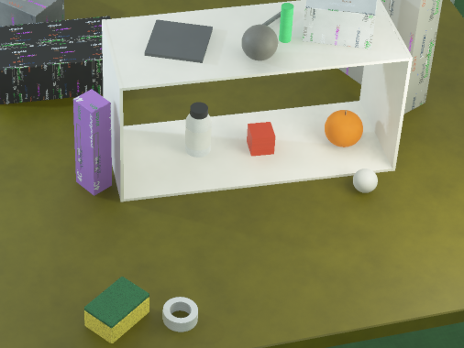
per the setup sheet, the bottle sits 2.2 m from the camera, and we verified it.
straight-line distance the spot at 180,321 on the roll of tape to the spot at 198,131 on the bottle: 0.4 m
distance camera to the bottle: 2.2 m
